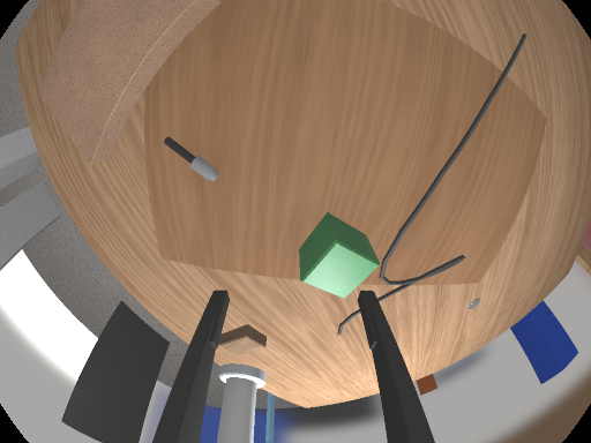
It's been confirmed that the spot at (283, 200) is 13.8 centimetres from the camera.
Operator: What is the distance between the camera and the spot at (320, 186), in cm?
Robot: 13.4
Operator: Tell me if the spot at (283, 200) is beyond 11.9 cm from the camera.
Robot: Yes.
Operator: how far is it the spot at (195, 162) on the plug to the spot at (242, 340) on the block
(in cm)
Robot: 18
